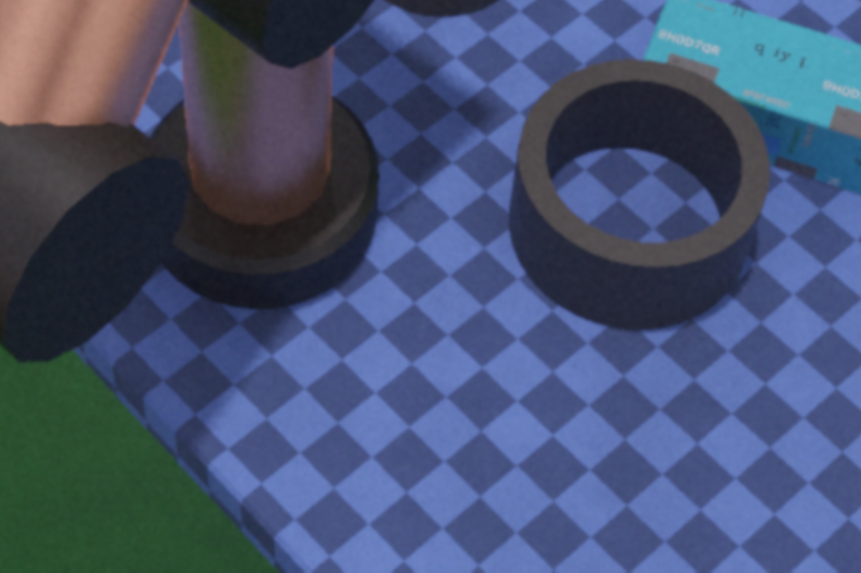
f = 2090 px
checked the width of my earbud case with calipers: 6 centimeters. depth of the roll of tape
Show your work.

True span ≈ 9.3 cm
Endpoints: (516, 164), (756, 224)
Span in the image = √((756 - 516)² + (224 - 164)²) = 247 px
Depth = focal length · true span / span in the image = 2090 · 9.3 / 247 = 78.7 cm
